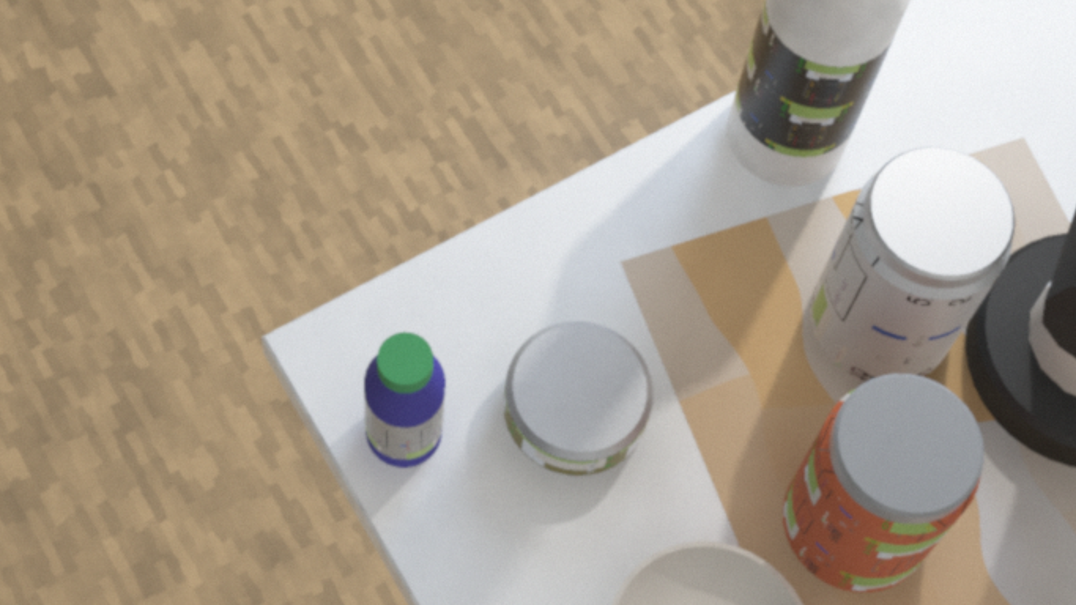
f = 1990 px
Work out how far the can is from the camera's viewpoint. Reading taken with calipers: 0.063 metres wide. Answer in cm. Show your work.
True size = 6.3 cm, as given
Edges: (506, 380), (648, 416)
Size in the image = sqrt((648 - 506)^2 + (416 - 380)^2) = 146 px
Distance = focal length * true size / size in the image = 1990 * 6.3 / 146 = 85.9 cm
